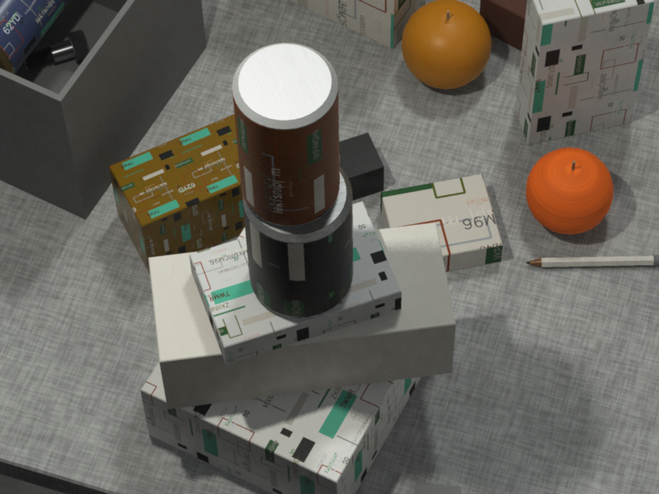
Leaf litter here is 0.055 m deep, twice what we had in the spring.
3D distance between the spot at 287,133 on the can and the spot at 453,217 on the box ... 0.43 m
